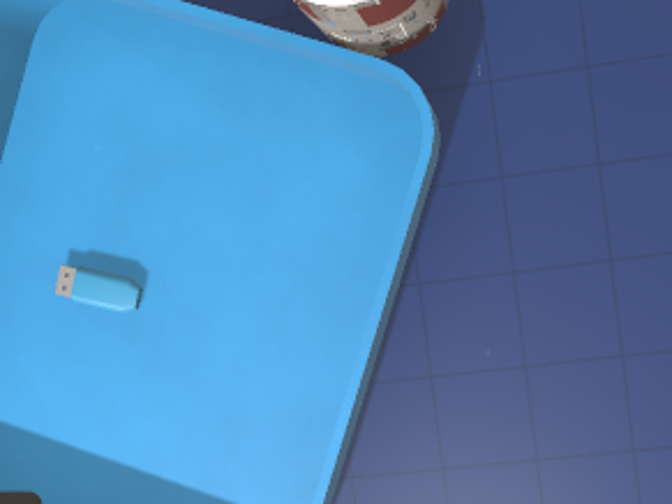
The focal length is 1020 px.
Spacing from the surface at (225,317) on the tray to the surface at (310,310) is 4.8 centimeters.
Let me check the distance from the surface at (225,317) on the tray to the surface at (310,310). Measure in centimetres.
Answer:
4.8
